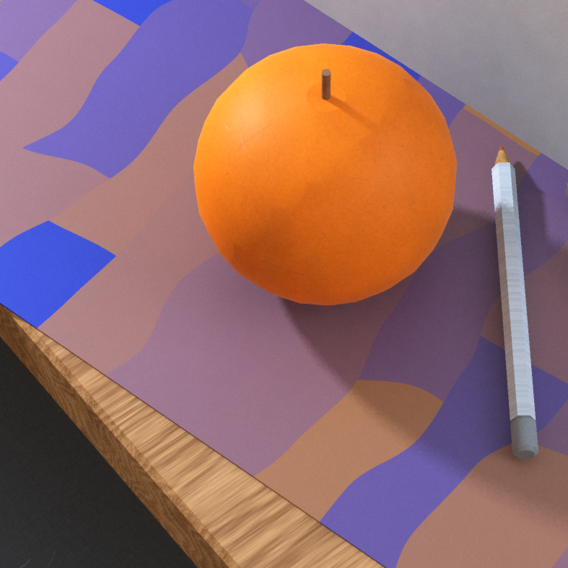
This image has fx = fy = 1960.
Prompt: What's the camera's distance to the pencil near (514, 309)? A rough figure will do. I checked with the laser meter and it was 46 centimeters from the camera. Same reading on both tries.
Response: 46 centimeters.

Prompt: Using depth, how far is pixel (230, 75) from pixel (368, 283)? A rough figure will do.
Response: ~9 centimeters.

